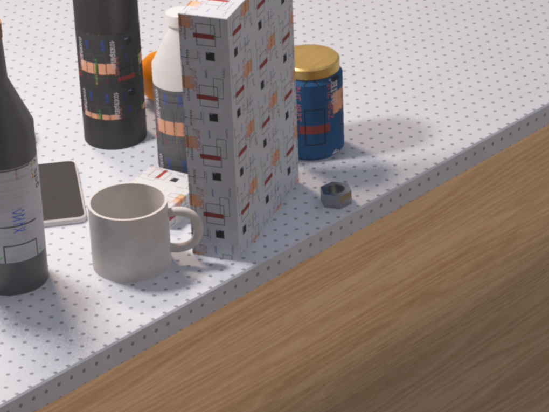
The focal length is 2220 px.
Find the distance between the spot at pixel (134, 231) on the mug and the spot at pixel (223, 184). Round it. 0.1 m.
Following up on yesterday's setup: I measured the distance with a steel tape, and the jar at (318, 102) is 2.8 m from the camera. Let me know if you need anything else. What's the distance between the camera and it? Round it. 2.8 m.
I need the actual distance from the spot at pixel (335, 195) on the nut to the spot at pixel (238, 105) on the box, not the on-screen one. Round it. 0.2 m.
